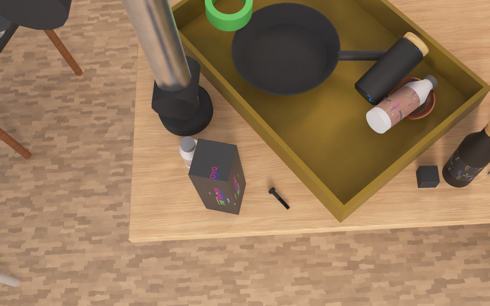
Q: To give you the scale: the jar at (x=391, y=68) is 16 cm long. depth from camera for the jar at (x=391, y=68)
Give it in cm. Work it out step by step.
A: Physical size = 16.0 cm, as given
Opposite edges: (363, 97), (420, 39)
Apparent size = √((420 - 363)² + (97 - 39)²) = 81 px
Focal length ≈ 530 px
Distance from the camera = focal length · physical size / apparent size = 530 · 16.0 / 81 = 104.7 cm
